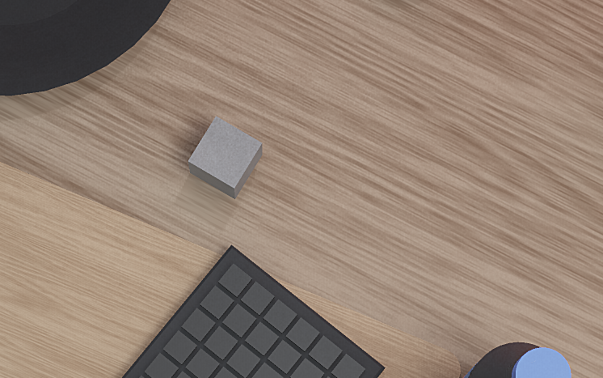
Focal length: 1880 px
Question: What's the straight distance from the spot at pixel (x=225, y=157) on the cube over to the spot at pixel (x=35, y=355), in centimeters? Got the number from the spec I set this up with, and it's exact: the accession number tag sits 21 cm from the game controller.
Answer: About 18 cm apart.

